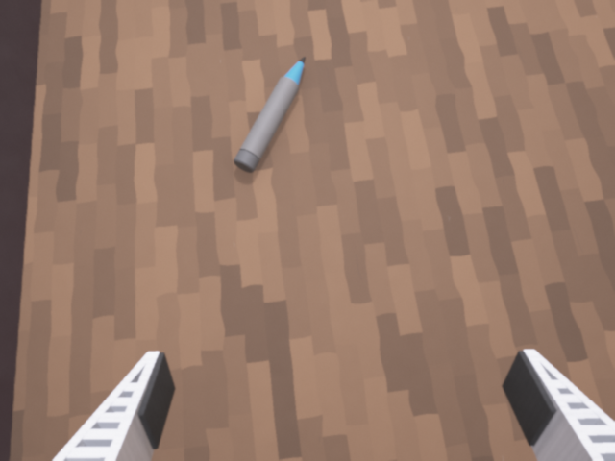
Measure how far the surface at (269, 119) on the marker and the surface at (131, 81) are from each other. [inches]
Just about 5.1 inches.
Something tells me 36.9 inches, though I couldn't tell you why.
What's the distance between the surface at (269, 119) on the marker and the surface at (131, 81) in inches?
Just about 5.1 inches.
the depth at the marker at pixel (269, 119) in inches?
It's roughly 12 inches from the lens.
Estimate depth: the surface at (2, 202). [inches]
It's about 27.7 inches away.
